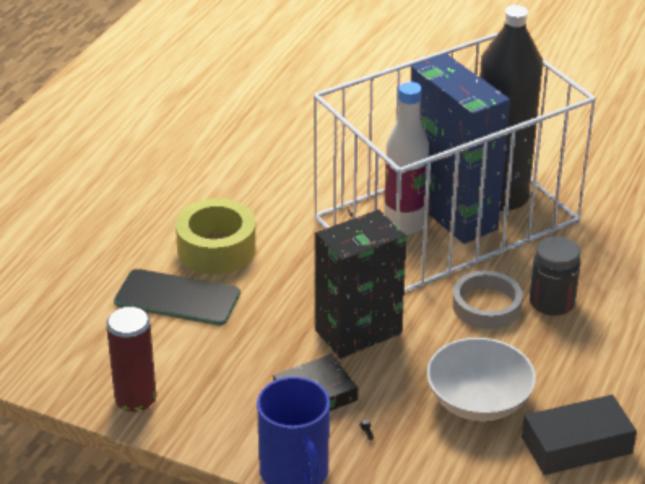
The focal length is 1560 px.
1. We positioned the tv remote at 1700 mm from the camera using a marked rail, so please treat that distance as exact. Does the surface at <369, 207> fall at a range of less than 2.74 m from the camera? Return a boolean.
true
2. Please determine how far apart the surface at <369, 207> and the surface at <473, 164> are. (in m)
~0.21 m
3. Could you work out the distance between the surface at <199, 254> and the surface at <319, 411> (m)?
~0.38 m
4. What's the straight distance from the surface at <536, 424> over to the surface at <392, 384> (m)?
~0.21 m
